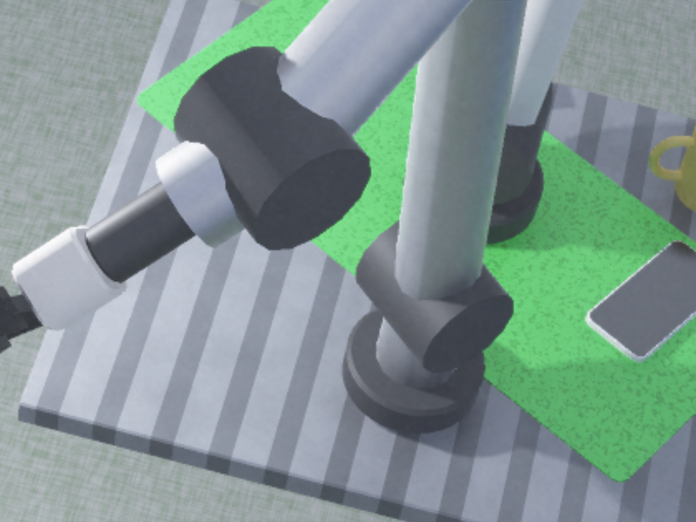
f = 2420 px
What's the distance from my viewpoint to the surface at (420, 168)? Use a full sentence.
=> The distance between the lens and the surface at (420, 168) is 186 cm.
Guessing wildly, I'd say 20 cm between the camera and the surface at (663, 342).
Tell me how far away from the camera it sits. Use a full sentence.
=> The camera sees the surface at (663, 342) at a depth of 220 cm.
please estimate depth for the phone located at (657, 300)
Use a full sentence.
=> The camera depth at the phone located at (657, 300) is 223 cm.
